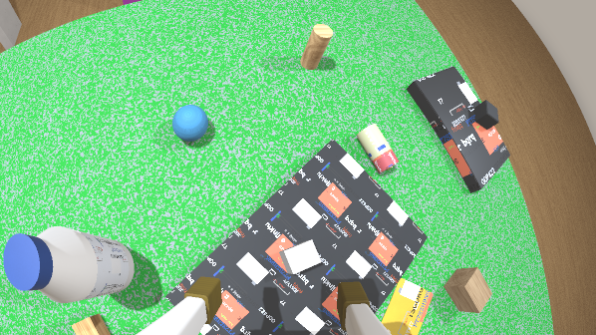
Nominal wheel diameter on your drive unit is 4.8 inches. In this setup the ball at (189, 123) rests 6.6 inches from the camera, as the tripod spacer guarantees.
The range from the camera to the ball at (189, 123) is 6.6 inches.
